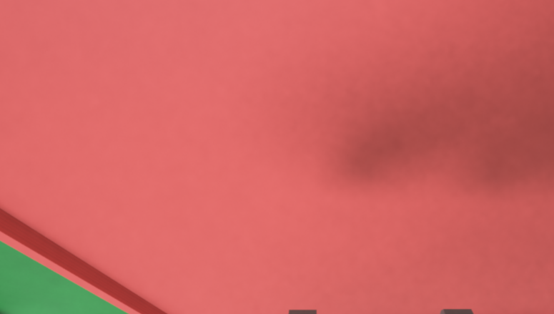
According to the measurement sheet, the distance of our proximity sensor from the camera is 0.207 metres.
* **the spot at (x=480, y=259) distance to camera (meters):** 0.197
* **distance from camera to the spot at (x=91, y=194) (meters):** 0.175
